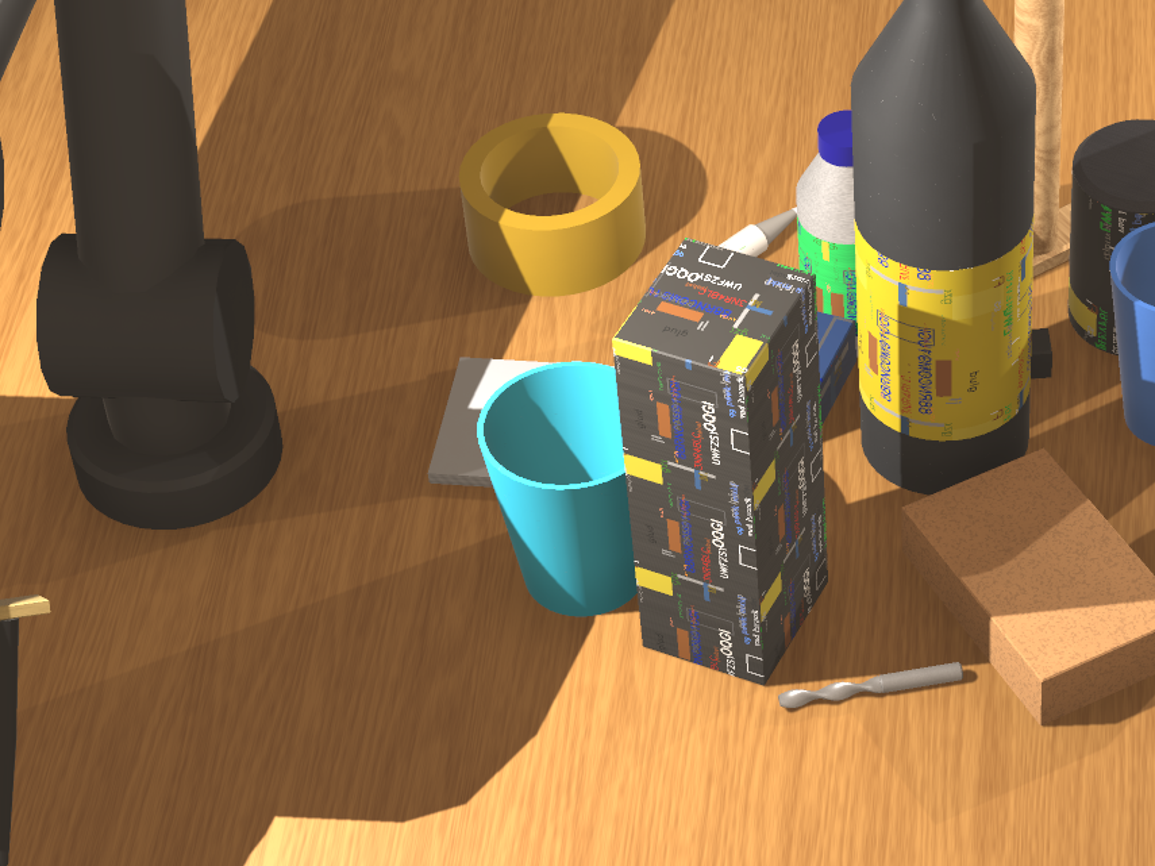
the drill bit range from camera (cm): 164
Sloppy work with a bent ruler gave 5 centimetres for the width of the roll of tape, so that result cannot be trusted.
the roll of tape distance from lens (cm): 182
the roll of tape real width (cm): 10
